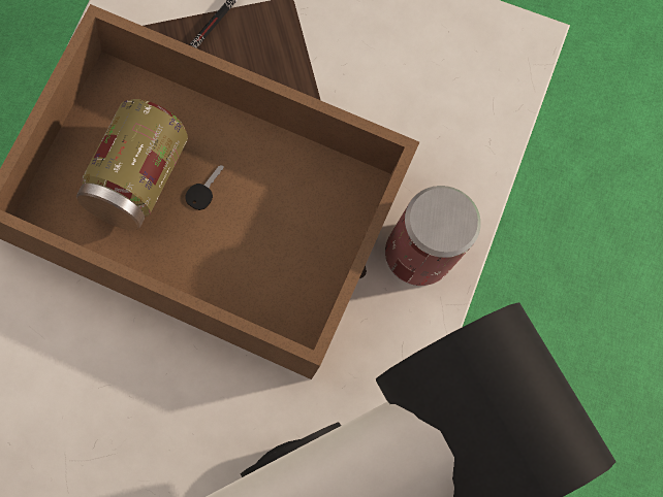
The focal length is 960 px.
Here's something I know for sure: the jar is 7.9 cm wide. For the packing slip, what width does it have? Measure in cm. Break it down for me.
Real span = 7.9 cm, as given
There's nothing to calculate: the width is 7.9 cm.
